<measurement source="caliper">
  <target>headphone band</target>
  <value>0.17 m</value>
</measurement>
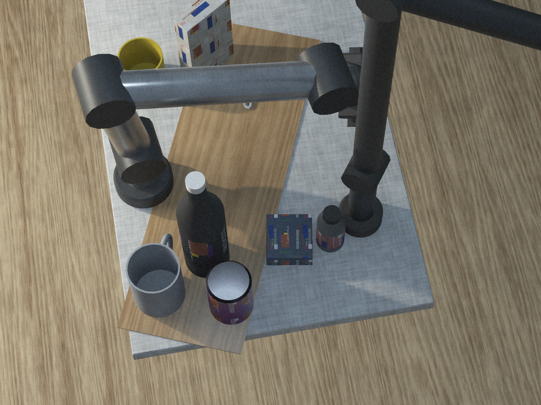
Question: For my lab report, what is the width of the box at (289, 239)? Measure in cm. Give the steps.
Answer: Distance from the camera: about 214.0 cm
Endpoints: (266, 239), (312, 239)
Span in the image = 312 - 266 = 46 px
Focal length: about 1270 px
Real span = distance from the camera * span in the image / focal length = 214.0 * 46 / 1270 = 7.8 cm
